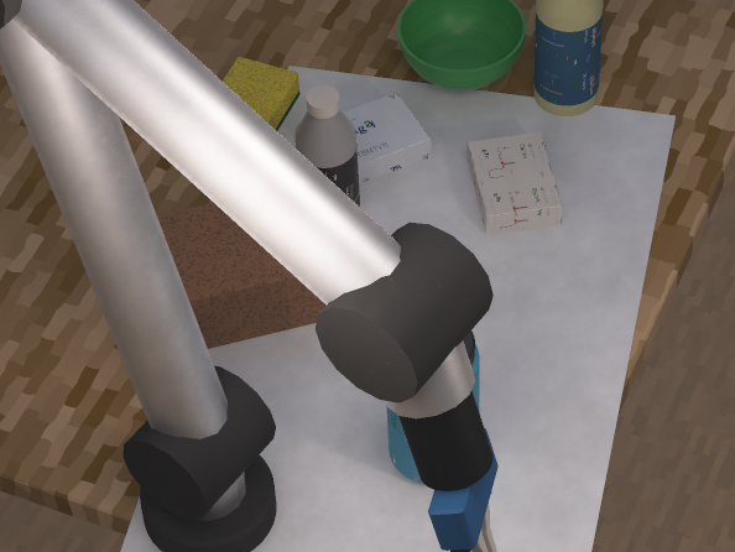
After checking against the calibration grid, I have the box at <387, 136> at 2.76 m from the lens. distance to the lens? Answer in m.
2.76

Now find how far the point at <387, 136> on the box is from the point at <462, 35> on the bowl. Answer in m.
0.21

